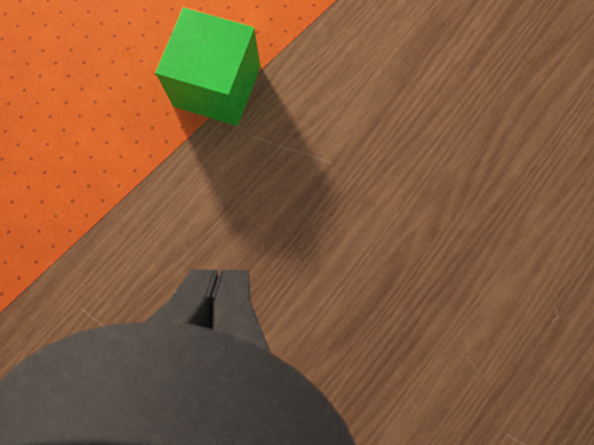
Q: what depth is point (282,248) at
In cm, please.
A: 24.5 cm.
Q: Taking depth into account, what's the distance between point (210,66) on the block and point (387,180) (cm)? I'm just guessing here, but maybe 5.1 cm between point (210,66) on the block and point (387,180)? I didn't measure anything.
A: 8.9 cm.
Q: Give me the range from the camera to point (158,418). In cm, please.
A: 6.5 cm.
